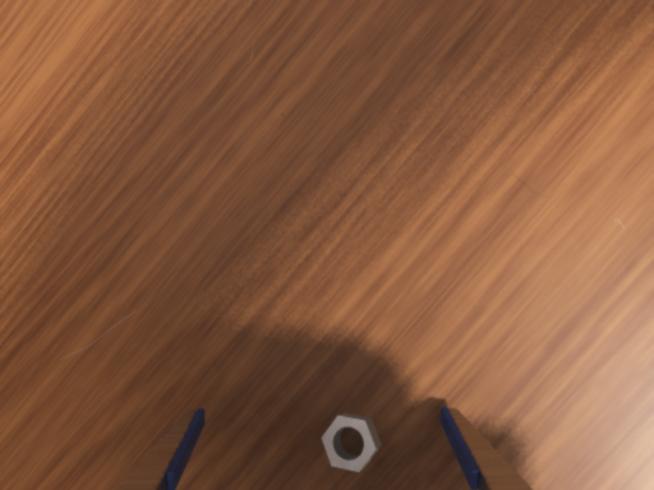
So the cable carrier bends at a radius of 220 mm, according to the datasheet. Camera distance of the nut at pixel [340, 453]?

Roughly 146 mm

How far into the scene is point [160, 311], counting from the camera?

Roughly 175 mm

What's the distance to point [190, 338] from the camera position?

Roughly 171 mm

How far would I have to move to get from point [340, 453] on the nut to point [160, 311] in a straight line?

Roughly 72 mm

